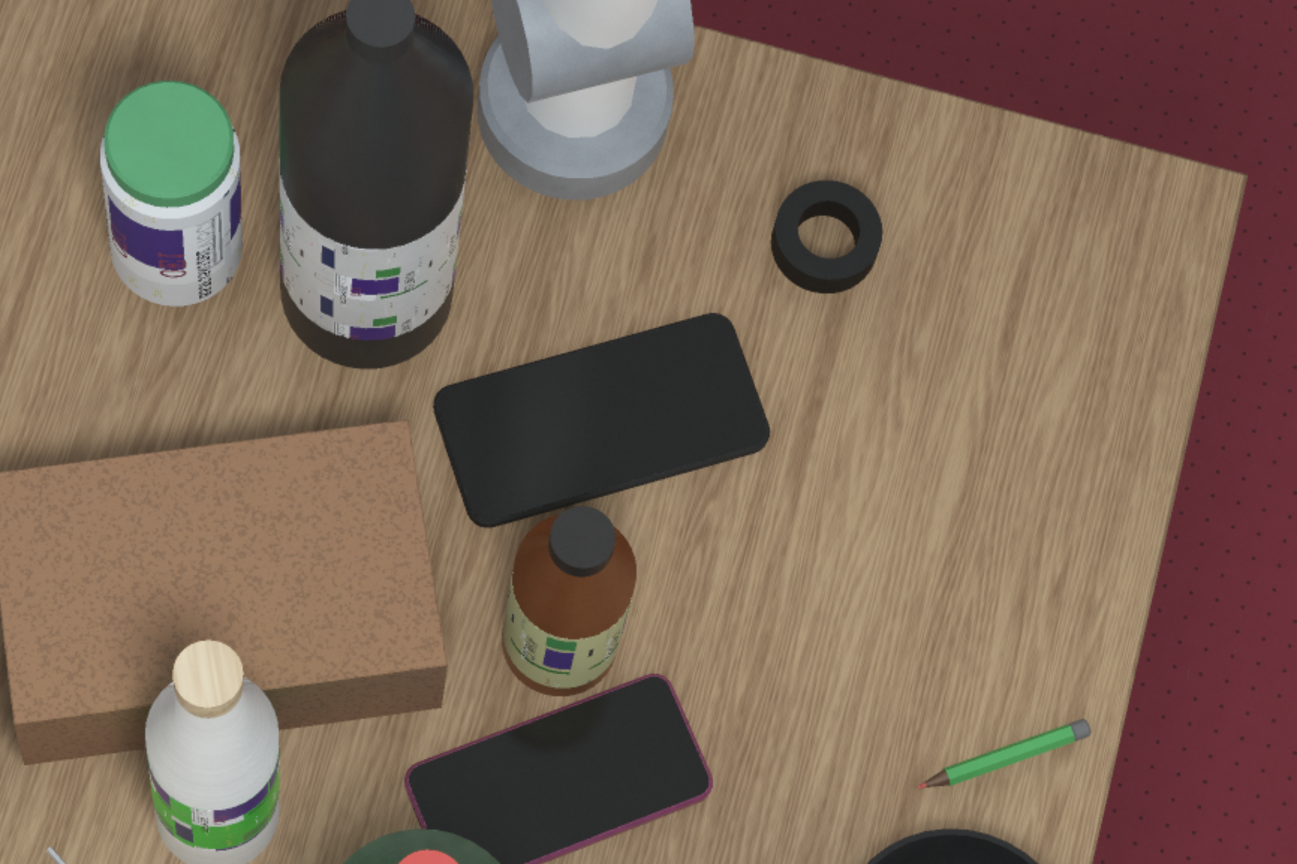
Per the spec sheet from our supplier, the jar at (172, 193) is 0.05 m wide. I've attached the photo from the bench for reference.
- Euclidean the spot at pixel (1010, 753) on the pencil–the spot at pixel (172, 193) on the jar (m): 0.38
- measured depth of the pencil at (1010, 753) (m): 1.48
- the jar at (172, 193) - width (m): 0.05
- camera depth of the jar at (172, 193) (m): 1.42
